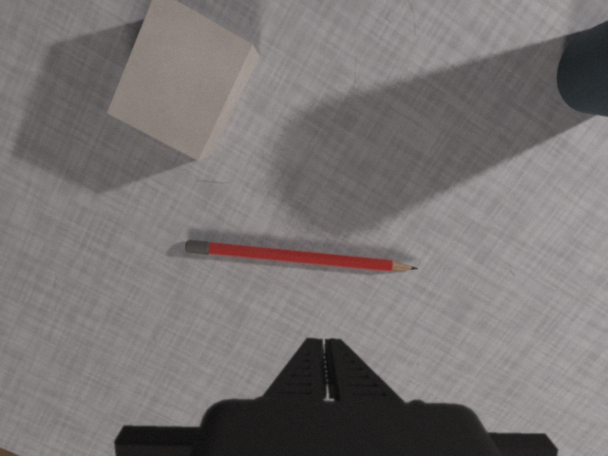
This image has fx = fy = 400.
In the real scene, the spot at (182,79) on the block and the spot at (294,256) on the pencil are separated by 12 cm, point to point.
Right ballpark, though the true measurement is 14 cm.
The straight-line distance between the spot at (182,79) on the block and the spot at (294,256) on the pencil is 14 cm.
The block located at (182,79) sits 23.2 cm from the camera.
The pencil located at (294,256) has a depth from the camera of 29.7 cm.
